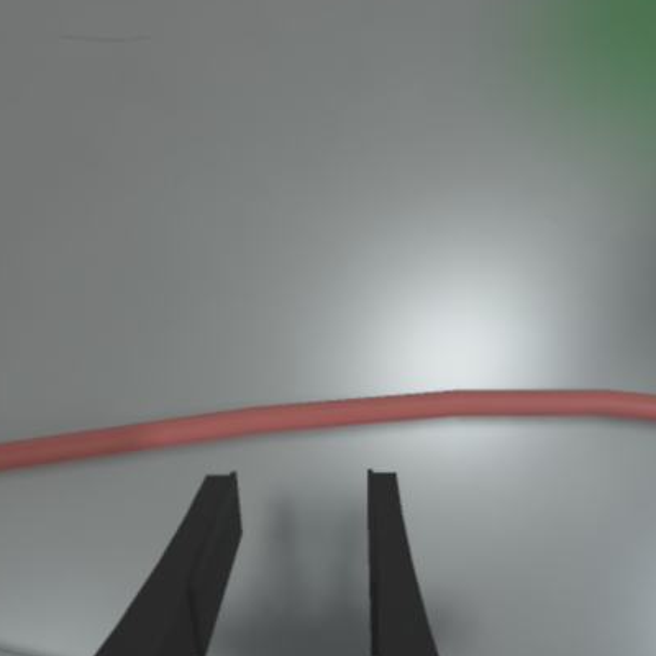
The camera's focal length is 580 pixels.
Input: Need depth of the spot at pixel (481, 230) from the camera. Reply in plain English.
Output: Close to 16.3 centimetres.
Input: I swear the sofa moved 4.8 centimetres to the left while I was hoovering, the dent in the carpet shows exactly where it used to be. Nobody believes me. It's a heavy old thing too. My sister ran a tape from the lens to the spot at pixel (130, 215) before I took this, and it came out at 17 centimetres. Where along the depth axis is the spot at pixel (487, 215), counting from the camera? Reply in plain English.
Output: The depth is 16.9 centimetres.
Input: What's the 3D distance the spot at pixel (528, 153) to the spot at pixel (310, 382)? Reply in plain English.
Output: I get 9.6 centimetres.
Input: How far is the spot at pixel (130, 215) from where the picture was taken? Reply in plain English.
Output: It's 17 centimetres away.
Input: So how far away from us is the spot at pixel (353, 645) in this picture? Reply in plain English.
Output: That's 13.4 centimetres.
